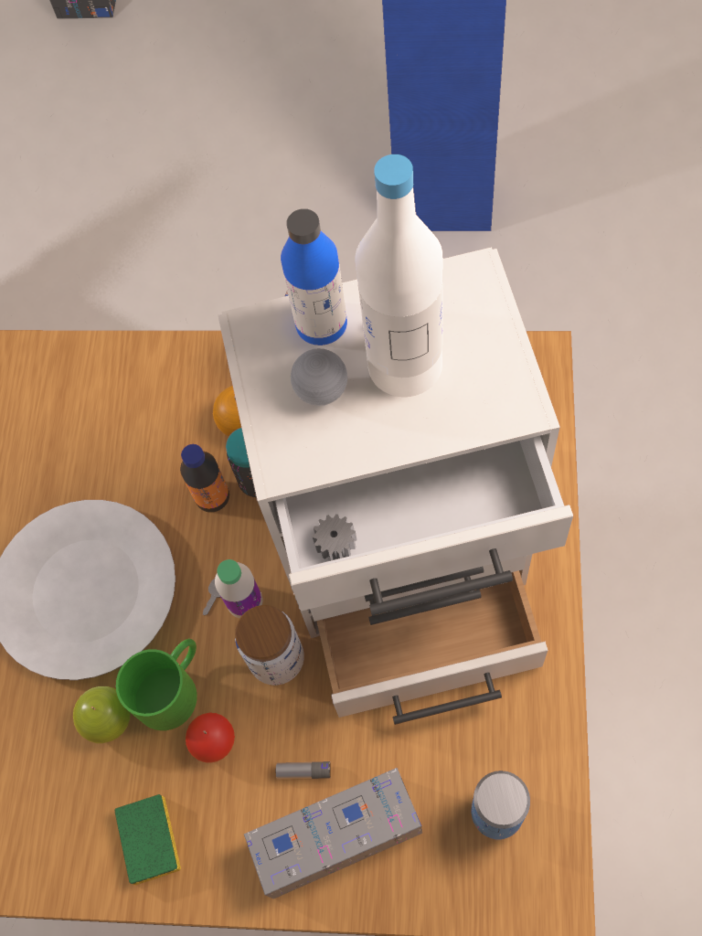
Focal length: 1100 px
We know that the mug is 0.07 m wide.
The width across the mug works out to 0.07 m.
